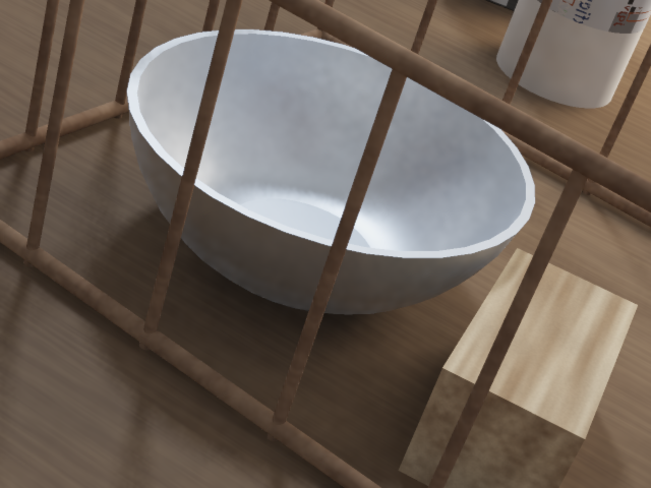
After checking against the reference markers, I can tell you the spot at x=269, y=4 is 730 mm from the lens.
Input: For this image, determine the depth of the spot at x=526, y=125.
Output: 329 mm
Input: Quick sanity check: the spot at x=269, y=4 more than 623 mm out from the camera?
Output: Yes
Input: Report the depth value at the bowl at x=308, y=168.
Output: 559 mm
